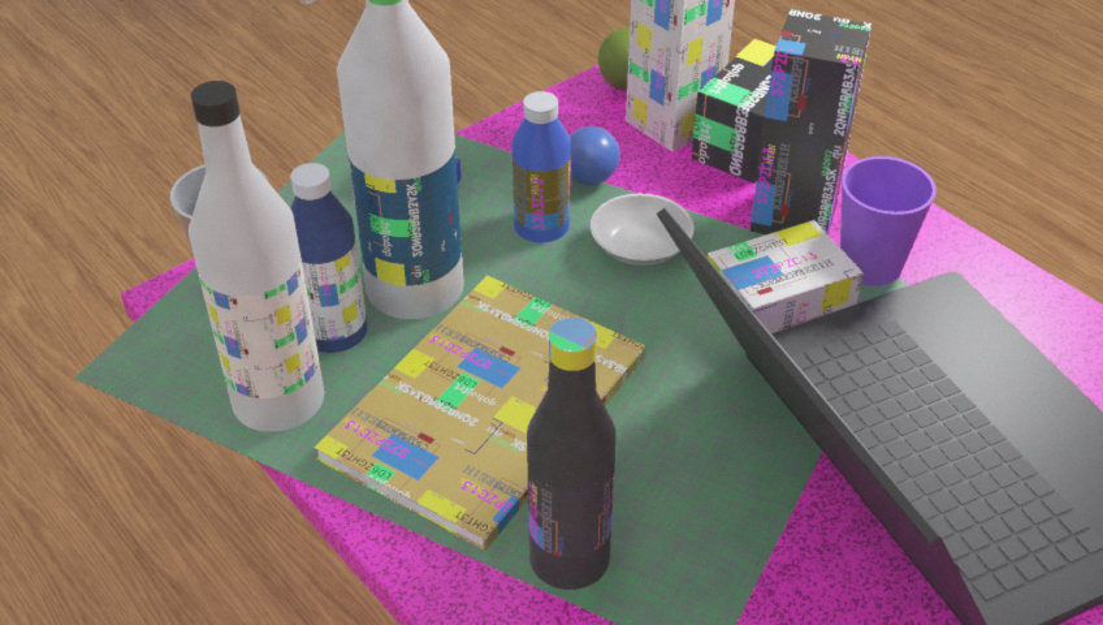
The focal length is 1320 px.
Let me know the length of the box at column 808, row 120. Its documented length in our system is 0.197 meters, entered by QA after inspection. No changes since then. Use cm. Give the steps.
Actual size = 19.7 cm (your figure)
No estimate is needed, so the answer is 19.7 cm.
